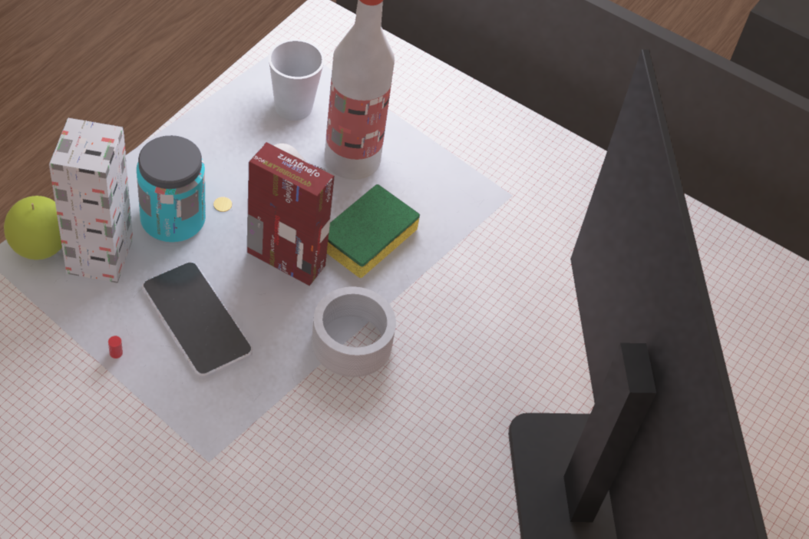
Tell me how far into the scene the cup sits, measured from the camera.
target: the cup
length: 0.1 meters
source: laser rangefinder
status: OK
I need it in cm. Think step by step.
Real span = 10.0 cm (from the question)
Opposite edges: (296, 39), (296, 120)
Span in the image = 120 - 39 = 81 px
Focal length ≈ 1330 px
Distance = focal length × real span / span in the image = 1330 × 10.0 / 81 = 164.2 cm
